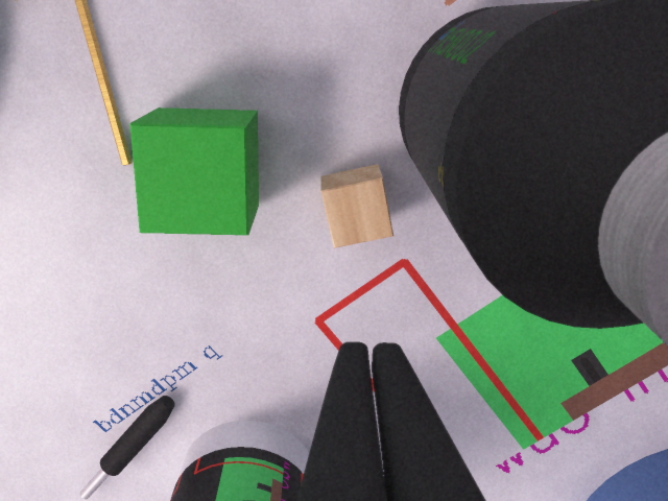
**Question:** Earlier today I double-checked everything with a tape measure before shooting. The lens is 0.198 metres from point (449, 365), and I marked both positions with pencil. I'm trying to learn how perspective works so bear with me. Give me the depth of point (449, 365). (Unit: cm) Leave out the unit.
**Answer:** 19.8

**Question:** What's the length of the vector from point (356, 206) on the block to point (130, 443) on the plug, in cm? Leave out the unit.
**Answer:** 10.8

